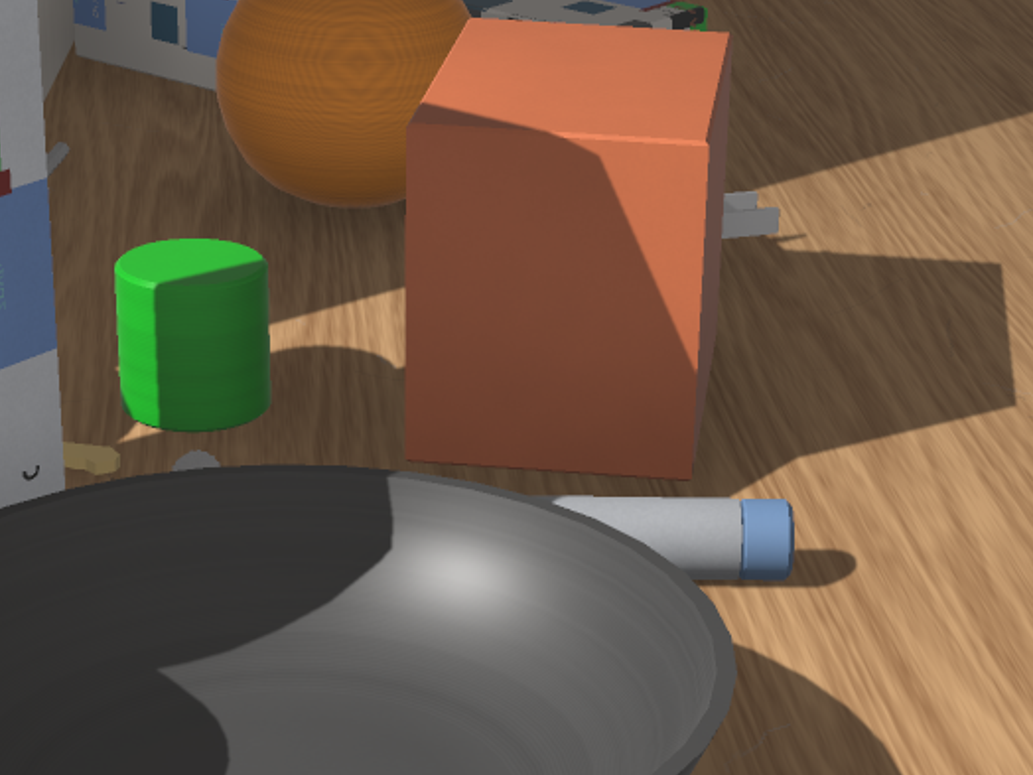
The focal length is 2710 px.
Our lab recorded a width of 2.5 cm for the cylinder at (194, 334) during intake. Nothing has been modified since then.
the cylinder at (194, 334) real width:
2.5 cm
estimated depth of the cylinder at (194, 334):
45.2 cm
